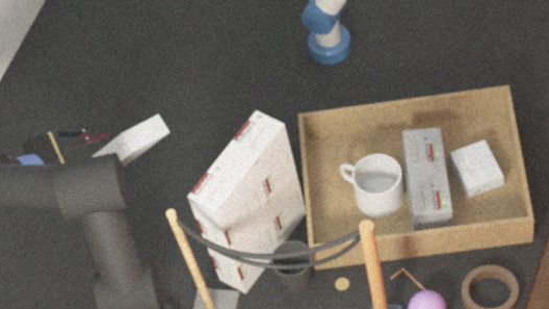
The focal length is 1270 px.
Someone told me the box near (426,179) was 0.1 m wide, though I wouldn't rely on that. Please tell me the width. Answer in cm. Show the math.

Distance ~ 230.7 cm
Endpoints: (405, 181), (447, 176)
Apparent size = sqrt((447 - 405)**2 + (181 - 176)**2) = 42 px
Actual size = distance * apparent size / focal length = 230.7 * 42 / 1270 = 7.6 cm
